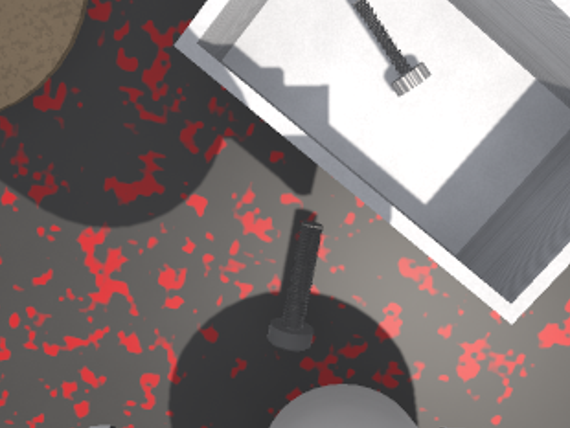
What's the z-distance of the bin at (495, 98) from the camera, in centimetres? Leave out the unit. 19.7
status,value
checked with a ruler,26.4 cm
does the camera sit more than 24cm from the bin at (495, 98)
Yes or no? Yes
